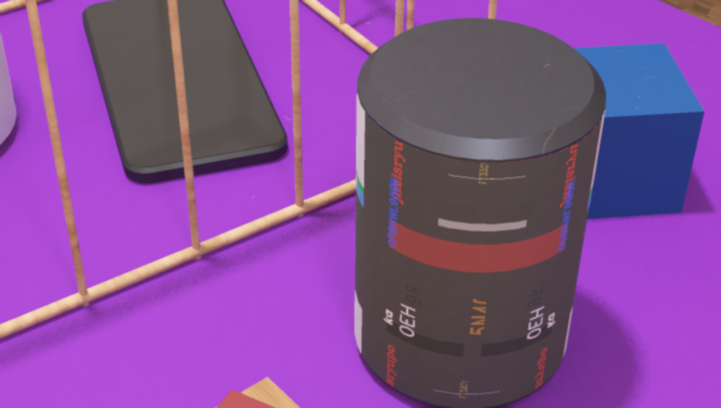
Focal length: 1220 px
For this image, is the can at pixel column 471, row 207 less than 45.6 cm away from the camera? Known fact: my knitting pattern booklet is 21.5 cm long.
yes
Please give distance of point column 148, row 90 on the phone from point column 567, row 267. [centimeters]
Roughly 23.3 cm in a straight line.
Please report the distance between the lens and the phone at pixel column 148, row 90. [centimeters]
Maybe 53.6 cm.
